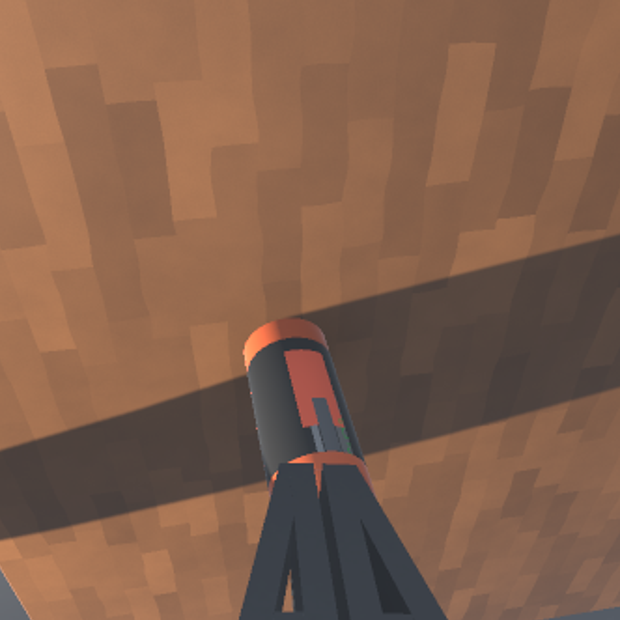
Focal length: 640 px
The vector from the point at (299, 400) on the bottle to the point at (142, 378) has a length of 103 mm.
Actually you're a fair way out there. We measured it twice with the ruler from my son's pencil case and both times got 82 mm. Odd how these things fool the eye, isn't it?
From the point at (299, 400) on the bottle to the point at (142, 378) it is 82 mm.
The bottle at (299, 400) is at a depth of 249 mm.
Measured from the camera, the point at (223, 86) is 205 mm away.
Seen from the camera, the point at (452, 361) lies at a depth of 325 mm.
